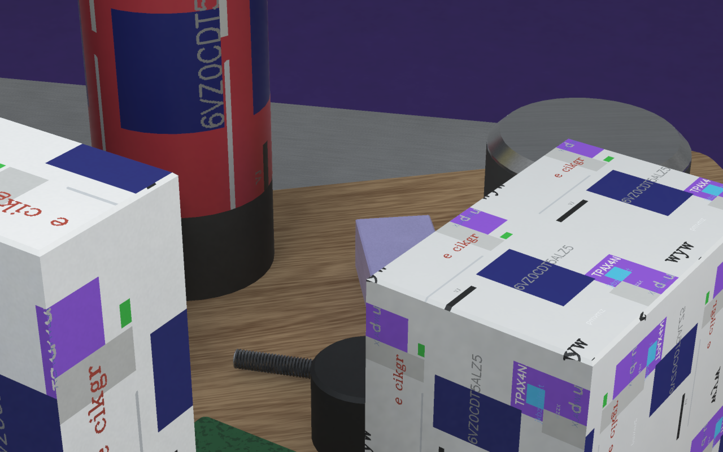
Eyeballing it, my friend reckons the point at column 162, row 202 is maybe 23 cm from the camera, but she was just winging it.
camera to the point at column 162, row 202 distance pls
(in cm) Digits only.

27.9

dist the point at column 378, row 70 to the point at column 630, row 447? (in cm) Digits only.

247.9

